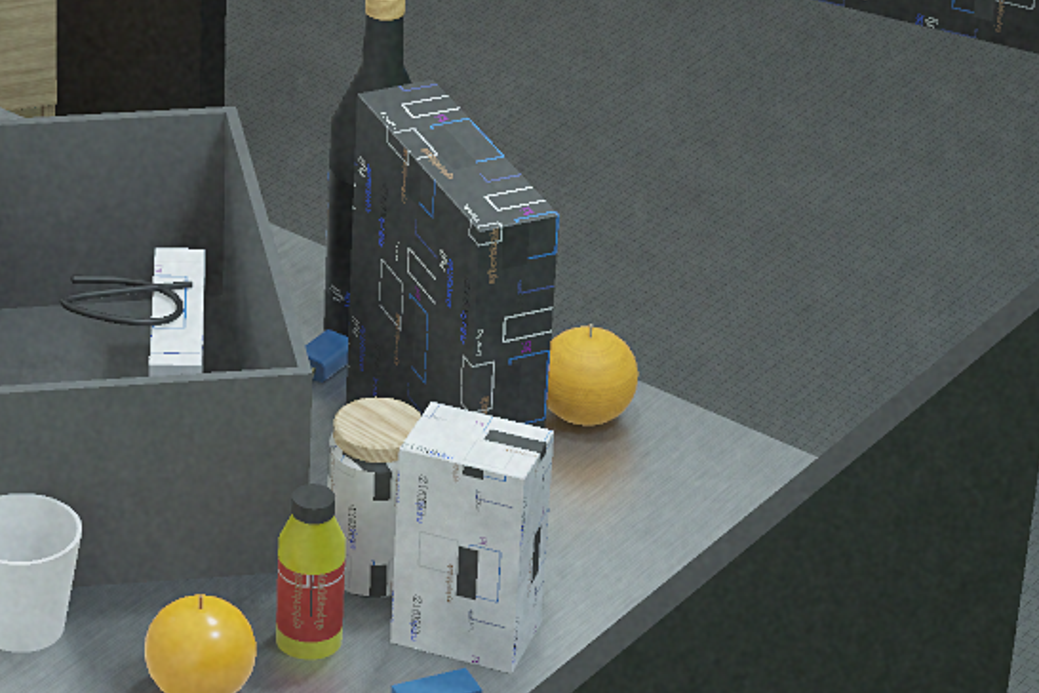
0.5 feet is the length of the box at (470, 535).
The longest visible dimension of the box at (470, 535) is 0.5 feet.
